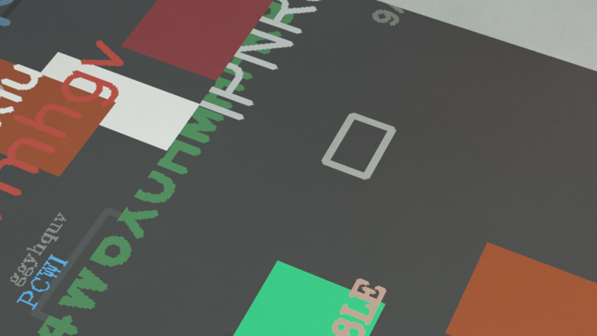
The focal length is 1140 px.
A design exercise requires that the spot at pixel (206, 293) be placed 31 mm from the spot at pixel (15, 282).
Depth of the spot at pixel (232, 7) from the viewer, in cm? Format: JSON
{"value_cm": 28.4}
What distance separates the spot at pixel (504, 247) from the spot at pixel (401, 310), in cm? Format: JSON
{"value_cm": 2.7}
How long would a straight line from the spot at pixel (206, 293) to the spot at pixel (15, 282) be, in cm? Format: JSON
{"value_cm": 4}
